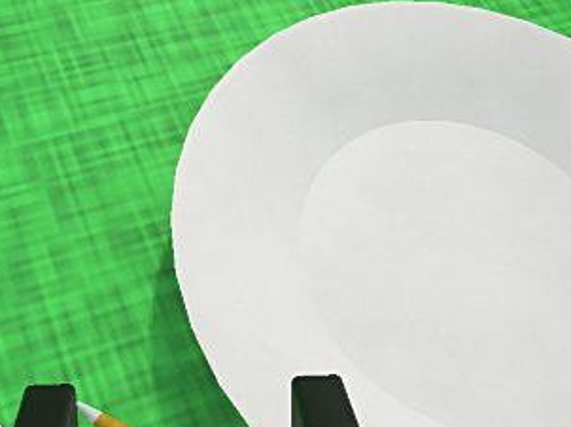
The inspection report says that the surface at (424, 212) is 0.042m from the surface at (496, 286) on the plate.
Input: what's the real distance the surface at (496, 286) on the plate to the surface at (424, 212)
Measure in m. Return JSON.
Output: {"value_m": 0.042}
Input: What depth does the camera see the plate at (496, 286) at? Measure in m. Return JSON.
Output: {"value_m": 0.373}
